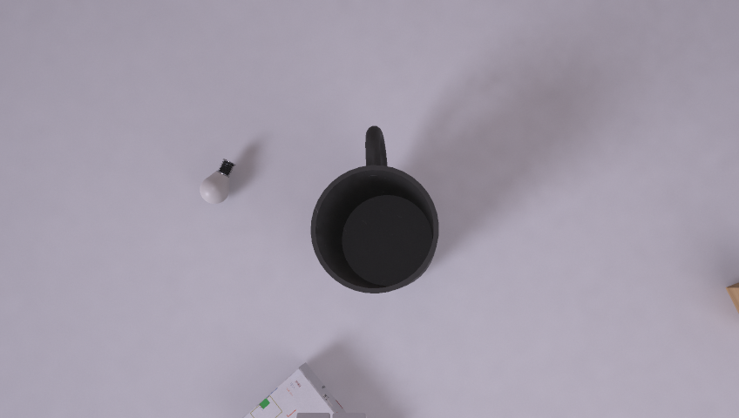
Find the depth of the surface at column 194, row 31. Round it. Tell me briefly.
Estimated at 45 cm.

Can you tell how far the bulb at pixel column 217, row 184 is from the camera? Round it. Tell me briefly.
Around 40 cm.

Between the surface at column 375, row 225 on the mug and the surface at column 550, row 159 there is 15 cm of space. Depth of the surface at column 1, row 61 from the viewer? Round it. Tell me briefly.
The camera is 48 cm from the surface at column 1, row 61.

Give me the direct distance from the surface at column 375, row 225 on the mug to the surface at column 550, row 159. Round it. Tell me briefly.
It's 15 cm.

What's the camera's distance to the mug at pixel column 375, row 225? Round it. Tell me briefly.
41 cm from the camera.

